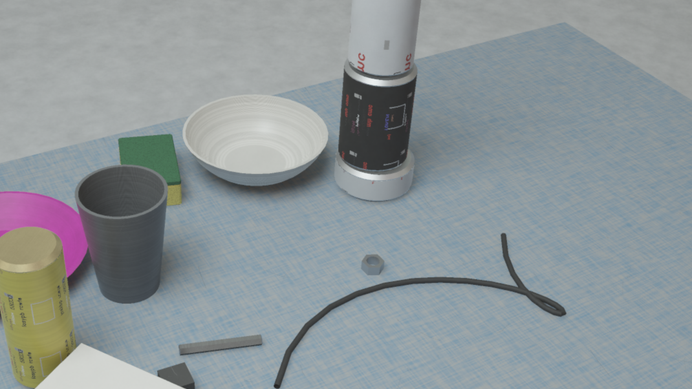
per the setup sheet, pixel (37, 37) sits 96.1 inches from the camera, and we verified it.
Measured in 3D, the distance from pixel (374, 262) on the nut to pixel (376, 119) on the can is 5 inches.
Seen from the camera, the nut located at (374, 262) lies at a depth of 33.1 inches.
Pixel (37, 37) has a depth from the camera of 96.1 inches.
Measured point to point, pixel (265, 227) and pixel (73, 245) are 6.6 inches apart.
